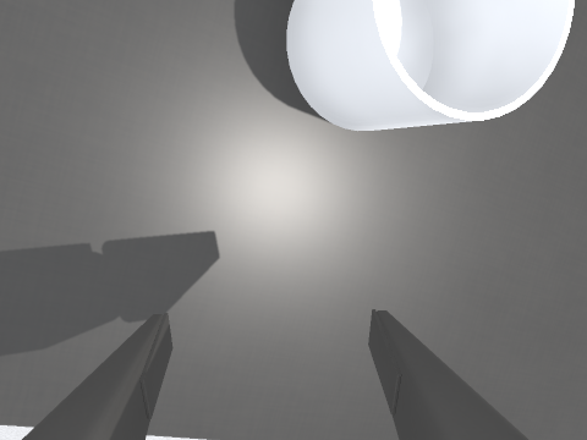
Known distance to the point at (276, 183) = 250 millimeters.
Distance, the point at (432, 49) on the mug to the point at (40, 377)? 309 millimeters
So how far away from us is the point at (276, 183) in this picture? 250 millimeters
